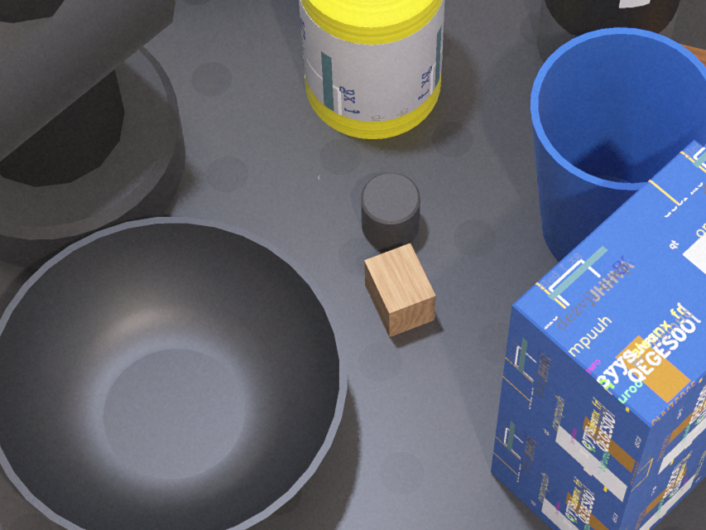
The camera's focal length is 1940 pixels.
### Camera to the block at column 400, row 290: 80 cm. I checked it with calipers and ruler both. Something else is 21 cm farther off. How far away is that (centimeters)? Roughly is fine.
101 cm

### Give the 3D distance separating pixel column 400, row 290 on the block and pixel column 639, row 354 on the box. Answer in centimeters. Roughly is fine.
~18 cm

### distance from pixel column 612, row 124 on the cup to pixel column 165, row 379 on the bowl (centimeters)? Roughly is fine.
~22 cm

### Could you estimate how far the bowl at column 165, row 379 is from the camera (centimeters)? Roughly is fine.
~80 cm

